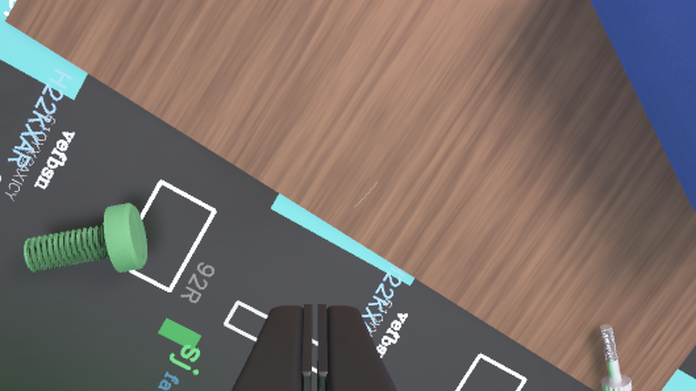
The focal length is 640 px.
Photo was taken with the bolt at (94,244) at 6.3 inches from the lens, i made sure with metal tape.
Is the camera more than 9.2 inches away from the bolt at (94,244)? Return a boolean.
false
